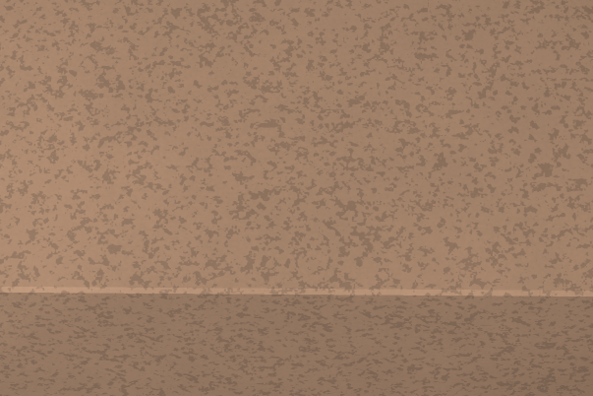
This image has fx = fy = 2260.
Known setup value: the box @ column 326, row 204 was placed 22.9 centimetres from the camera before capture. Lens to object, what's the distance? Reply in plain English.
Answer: That's 22.9 centimetres.
